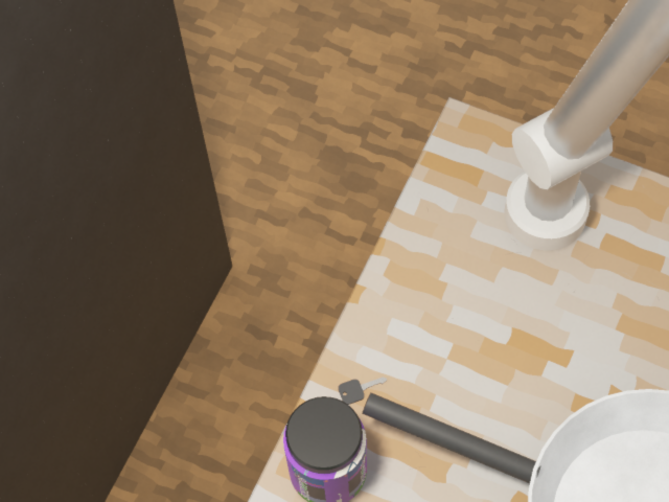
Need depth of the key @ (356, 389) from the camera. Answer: About 1351 millimetres.
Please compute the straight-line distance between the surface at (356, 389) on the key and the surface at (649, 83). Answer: About 1242 millimetres.
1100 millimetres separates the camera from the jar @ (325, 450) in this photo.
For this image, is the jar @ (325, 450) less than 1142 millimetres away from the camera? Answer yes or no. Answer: Yes.
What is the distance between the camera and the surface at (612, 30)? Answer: About 964 millimetres.
